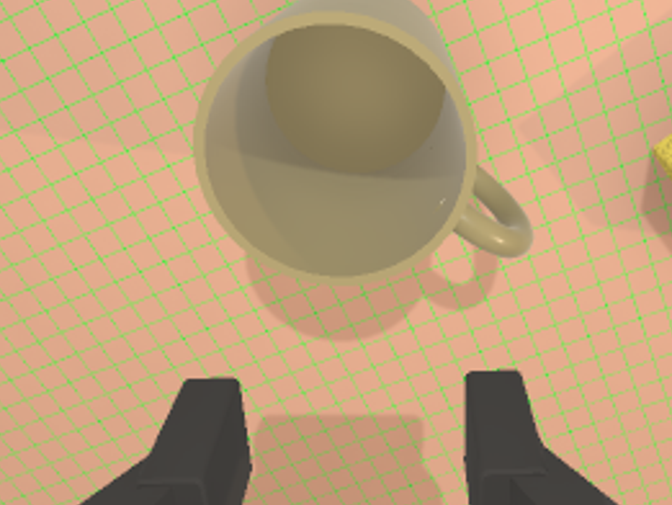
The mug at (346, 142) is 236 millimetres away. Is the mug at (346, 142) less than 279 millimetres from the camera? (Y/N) Y
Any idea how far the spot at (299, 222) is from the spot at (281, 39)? Around 66 millimetres
